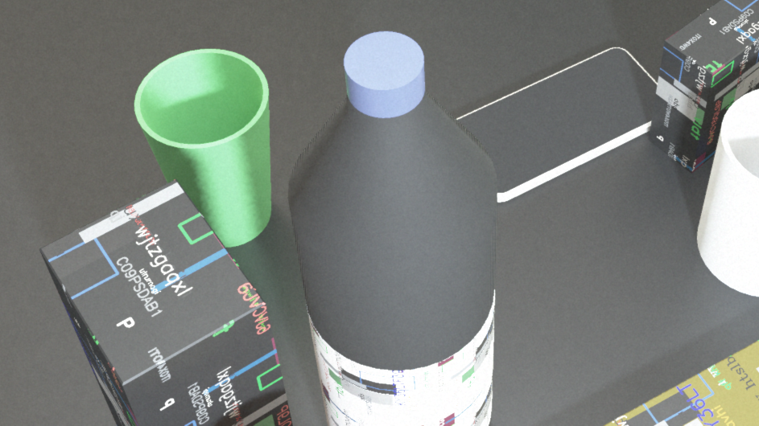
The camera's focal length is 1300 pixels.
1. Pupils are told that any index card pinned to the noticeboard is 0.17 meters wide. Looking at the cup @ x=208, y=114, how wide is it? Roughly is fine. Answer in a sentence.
Width-wise, the cup @ x=208, y=114 comes in at 0.07 meters.
